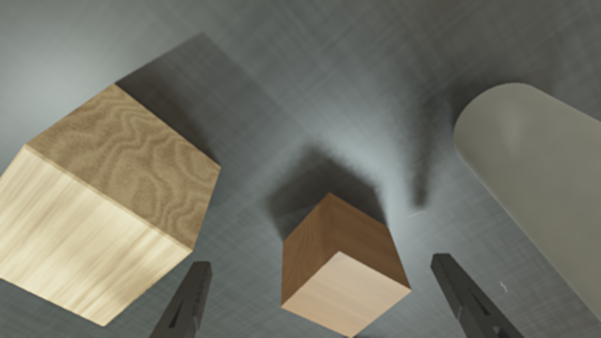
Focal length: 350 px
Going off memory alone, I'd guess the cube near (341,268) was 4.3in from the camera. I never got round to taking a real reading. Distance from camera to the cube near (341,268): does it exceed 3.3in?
Yes.
